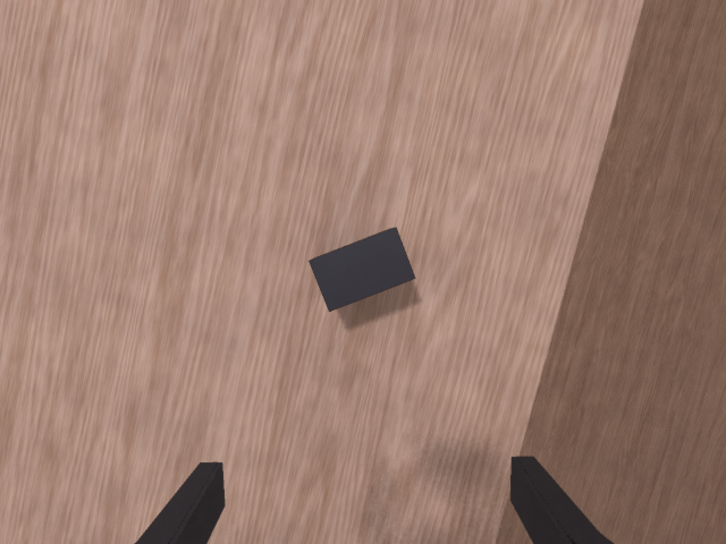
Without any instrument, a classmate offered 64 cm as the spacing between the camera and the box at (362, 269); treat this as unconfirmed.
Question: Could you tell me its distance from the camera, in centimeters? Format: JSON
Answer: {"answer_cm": 32.3}

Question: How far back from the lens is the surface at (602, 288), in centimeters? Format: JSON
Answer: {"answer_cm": 121.5}

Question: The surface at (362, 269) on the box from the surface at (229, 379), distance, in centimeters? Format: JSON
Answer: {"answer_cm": 17.4}

